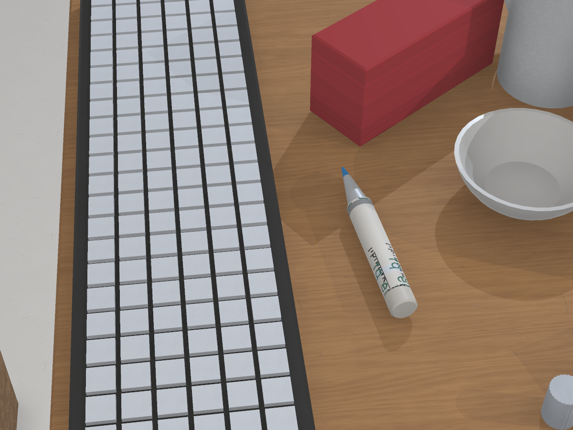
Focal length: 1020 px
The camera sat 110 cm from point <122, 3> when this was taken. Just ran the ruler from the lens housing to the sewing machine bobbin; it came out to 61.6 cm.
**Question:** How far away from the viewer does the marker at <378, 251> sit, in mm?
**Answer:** Roughly 856 mm

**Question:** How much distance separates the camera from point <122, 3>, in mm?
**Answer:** 1100 mm

